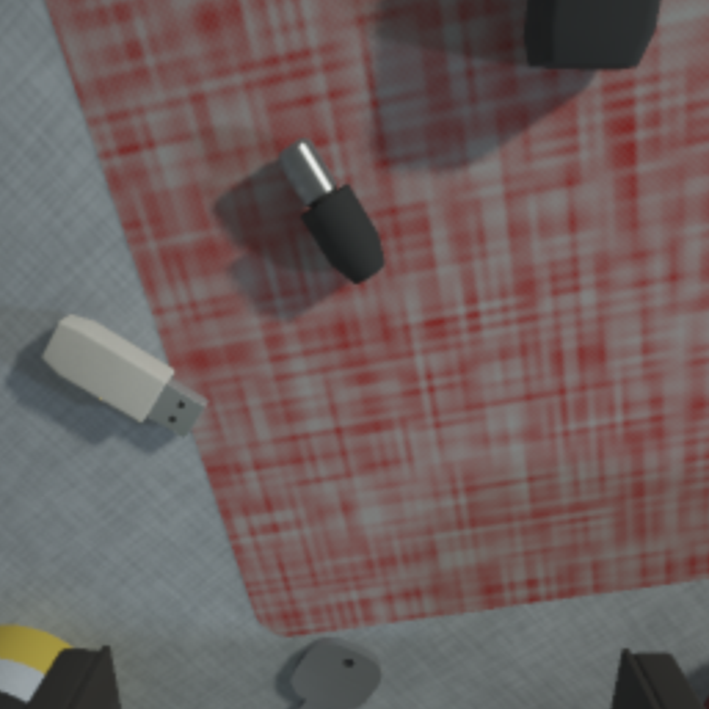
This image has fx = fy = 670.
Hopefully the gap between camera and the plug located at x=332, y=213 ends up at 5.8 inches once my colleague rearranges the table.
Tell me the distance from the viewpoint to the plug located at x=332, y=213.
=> 6.2 inches
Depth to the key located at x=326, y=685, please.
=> 8.6 inches
